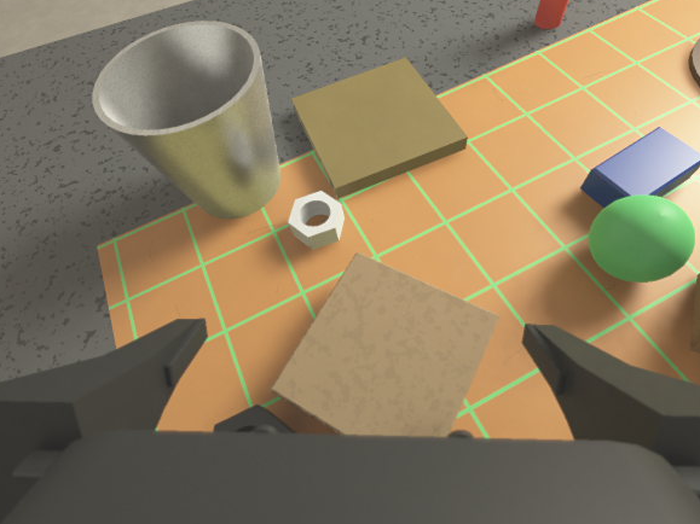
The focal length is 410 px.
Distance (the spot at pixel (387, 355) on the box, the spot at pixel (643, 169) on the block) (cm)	16
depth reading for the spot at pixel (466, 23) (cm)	30
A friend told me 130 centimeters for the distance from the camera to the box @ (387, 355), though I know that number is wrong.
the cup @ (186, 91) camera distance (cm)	22
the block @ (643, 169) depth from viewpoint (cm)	20
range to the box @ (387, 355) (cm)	17
